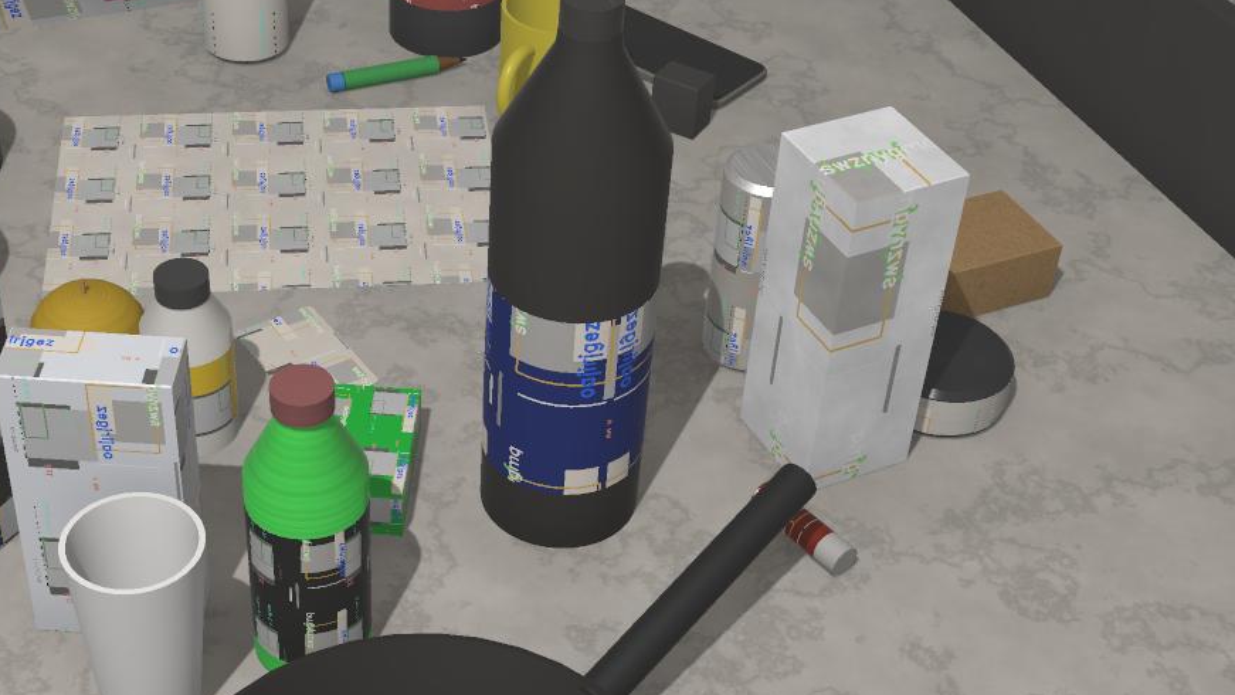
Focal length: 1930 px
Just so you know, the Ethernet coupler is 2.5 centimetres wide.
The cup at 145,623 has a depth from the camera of 87.5 centimetres.
